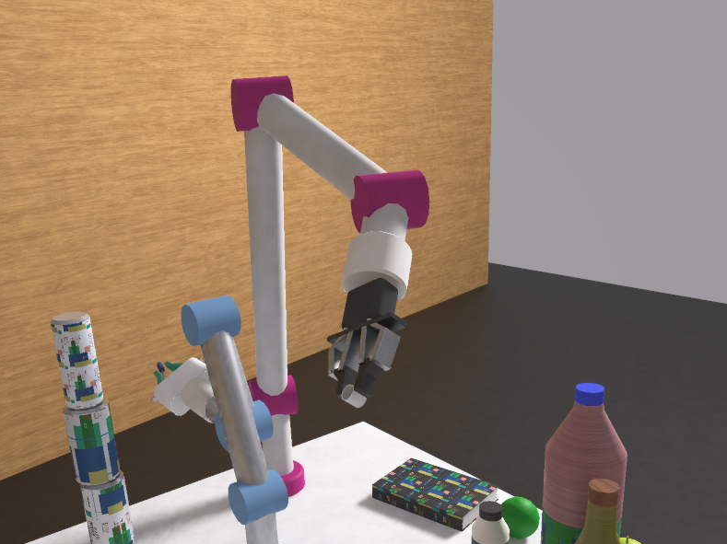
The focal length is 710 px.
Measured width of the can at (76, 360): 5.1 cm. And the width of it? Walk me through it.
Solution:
Real span ~ 5.1 cm, as given
No estimate is needed, so the answer is 5.1 cm.
